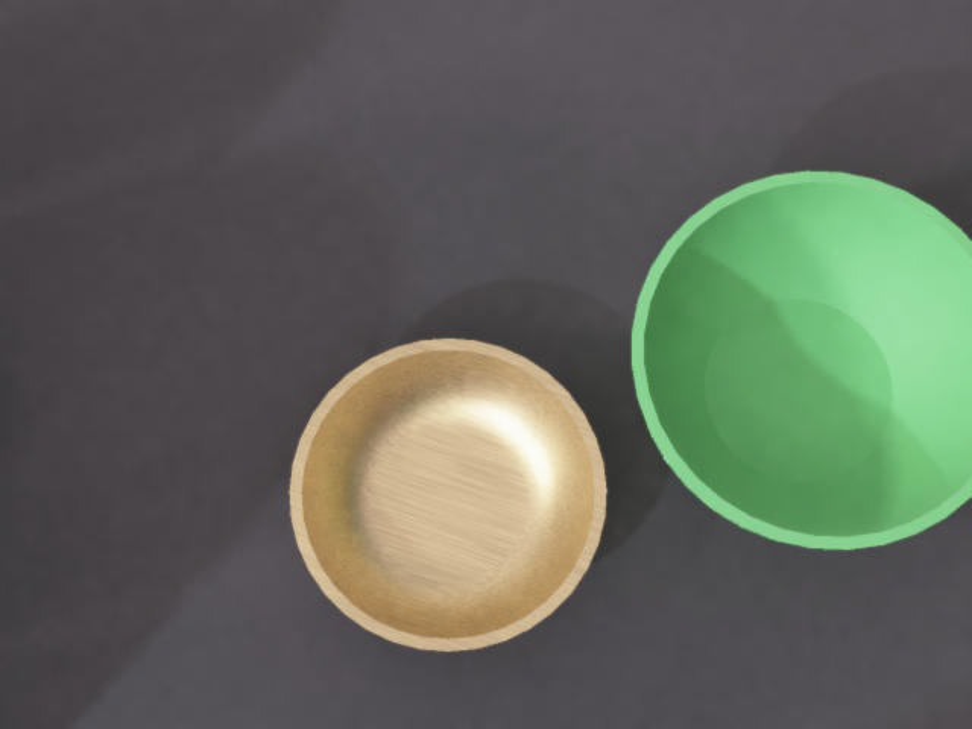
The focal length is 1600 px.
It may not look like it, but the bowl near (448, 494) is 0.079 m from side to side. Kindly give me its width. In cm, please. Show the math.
Physical span = 7.9 cm (your figure)
Answer: 7.9 cm
